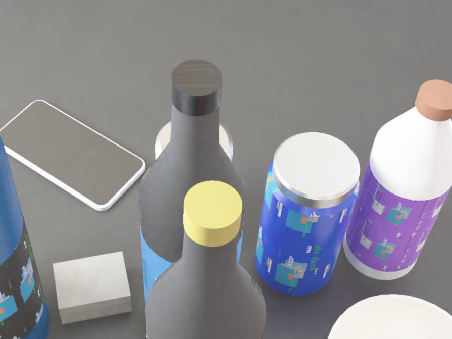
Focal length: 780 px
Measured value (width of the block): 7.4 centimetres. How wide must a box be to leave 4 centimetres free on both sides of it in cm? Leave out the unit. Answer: 15.4
